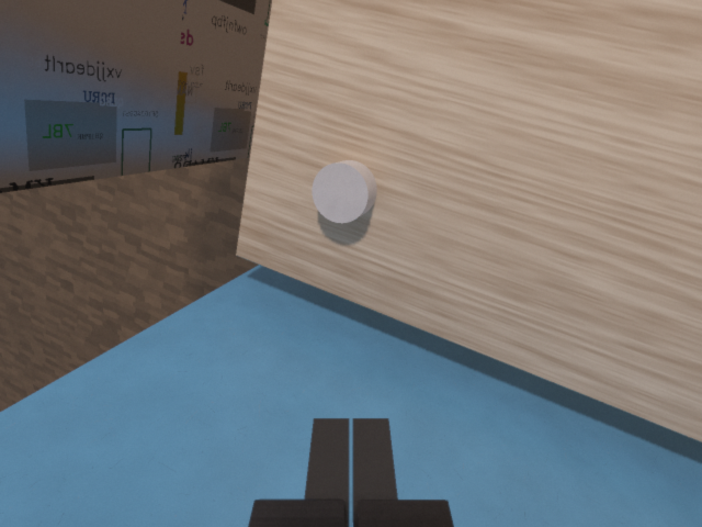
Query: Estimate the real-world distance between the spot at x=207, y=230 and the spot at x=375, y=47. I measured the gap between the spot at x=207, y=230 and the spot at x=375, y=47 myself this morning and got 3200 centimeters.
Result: 3200 centimeters can't be right. It looks like about 140.7 centimeters.
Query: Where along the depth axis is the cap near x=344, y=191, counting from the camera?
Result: 40.4 centimeters
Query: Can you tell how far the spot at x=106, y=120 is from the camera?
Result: 63.7 centimeters
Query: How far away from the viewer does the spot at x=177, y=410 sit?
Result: 33.7 centimeters
